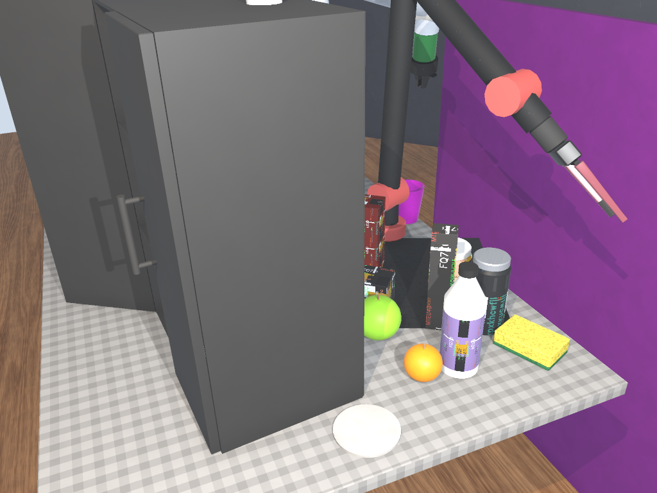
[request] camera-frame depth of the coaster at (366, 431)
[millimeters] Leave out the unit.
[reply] 882
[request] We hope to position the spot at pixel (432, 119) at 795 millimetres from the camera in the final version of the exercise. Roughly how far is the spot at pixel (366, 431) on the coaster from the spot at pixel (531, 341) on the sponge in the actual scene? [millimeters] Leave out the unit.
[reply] 340
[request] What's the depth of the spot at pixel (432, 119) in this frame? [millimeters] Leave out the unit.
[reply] 4198
